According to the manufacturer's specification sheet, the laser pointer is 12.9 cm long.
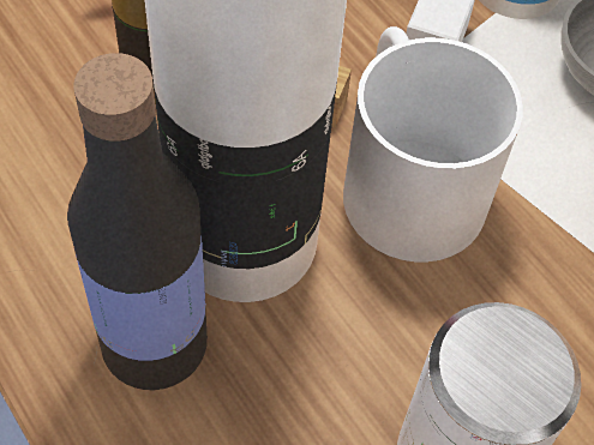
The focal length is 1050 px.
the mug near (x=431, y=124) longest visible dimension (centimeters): 13
